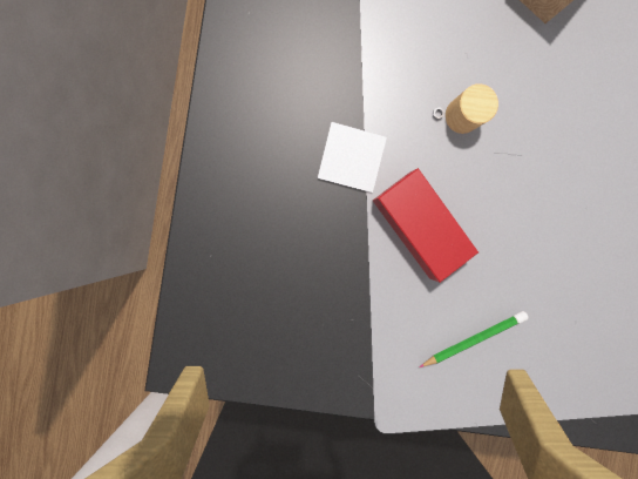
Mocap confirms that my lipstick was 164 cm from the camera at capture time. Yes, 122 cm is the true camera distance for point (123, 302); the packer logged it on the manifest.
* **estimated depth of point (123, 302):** 122 cm.
